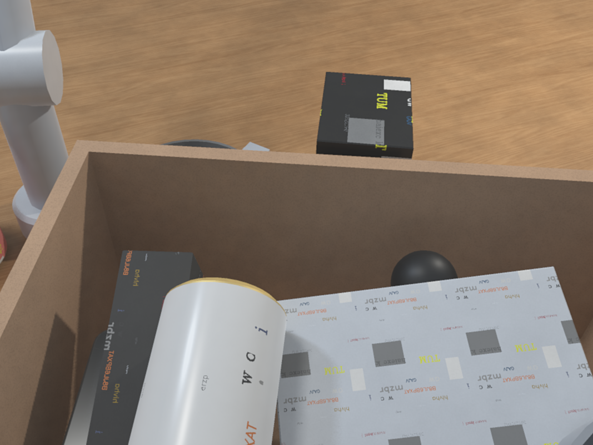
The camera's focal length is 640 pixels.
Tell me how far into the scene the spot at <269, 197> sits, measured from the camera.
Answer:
The camera sees the spot at <269, 197> at a depth of 17.5 inches.
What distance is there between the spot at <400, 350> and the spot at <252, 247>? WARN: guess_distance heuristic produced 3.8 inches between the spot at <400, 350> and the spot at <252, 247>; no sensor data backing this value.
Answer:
The 3D distance between the spot at <400, 350> and the spot at <252, 247> comes to 6.7 inches.
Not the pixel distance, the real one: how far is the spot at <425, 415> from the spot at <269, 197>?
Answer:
A straight line from the spot at <425, 415> to the spot at <269, 197> would be 7.3 inches long.
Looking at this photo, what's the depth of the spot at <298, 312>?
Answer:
Measured from the camera, the spot at <298, 312> is 14.3 inches away.
